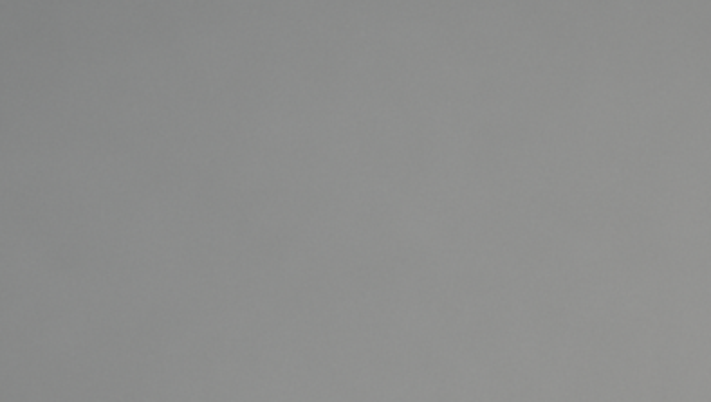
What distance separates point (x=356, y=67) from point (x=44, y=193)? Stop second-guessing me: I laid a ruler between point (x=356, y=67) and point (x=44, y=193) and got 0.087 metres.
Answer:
0.087 metres
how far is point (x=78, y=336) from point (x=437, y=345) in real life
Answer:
Roughly 0.082 metres
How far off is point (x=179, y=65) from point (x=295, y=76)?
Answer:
Roughly 0.031 metres
